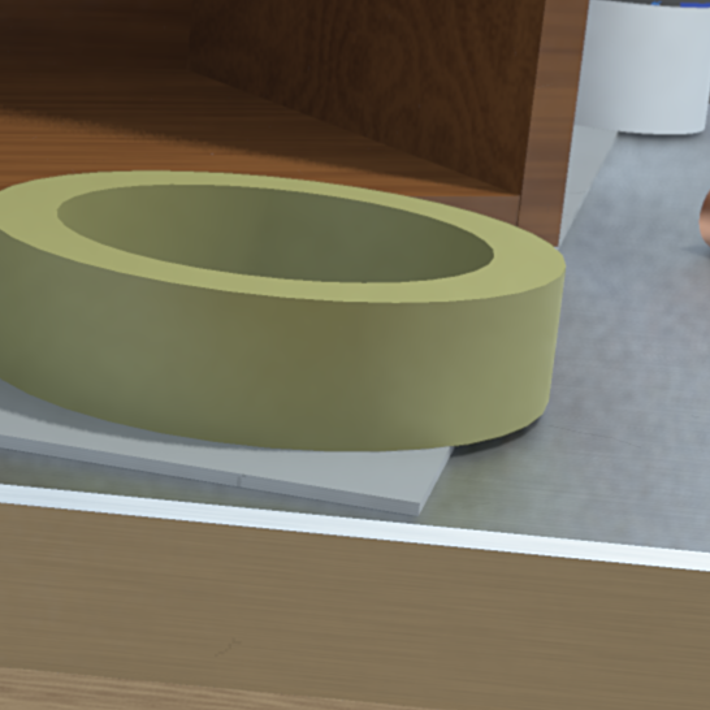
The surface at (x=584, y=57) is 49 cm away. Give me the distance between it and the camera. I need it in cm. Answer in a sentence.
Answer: The z-distance from the camera to the surface at (x=584, y=57) is 49 cm.
